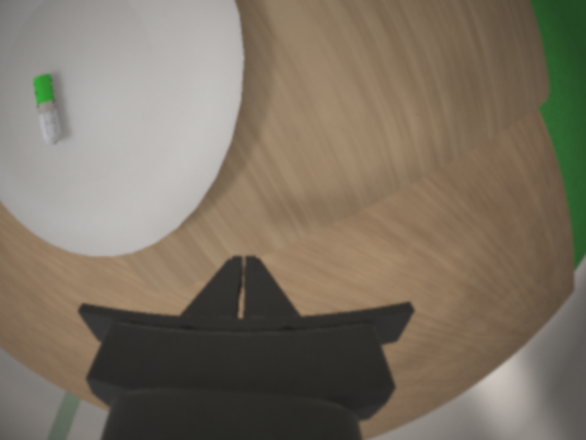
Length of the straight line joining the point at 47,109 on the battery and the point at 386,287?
Approximately 31.8 centimeters.
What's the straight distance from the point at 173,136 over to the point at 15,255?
About 28.4 centimeters apart.
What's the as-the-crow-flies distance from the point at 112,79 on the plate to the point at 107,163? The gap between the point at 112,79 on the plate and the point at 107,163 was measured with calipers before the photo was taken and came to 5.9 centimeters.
It comes to 5.9 centimeters.
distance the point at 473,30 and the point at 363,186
It comes to 15.3 centimeters.
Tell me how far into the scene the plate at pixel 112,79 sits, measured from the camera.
The camera is 11.4 centimeters from the plate at pixel 112,79.
